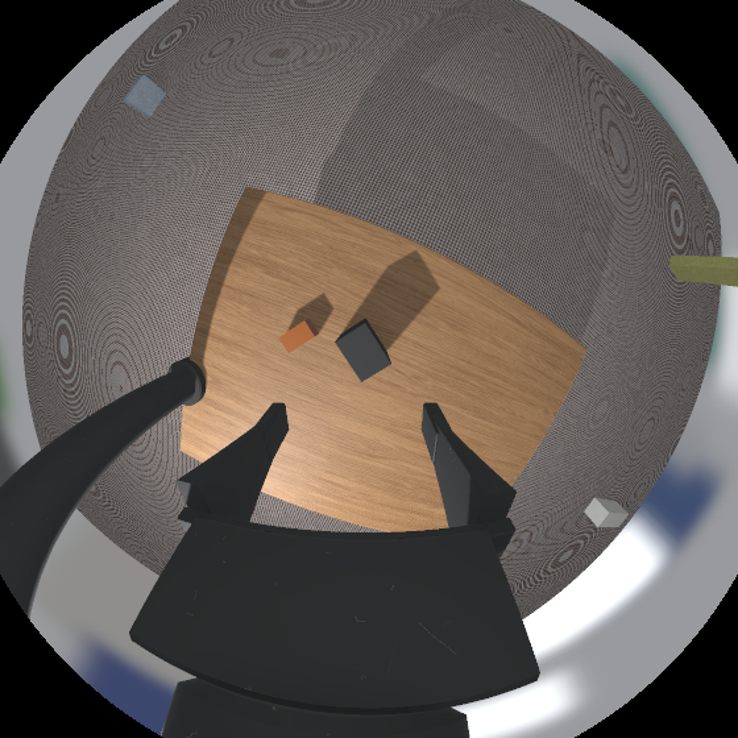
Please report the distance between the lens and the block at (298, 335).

Roughly 37.6 cm.

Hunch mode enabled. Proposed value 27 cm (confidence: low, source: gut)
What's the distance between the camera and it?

Roughly 37.6 cm.

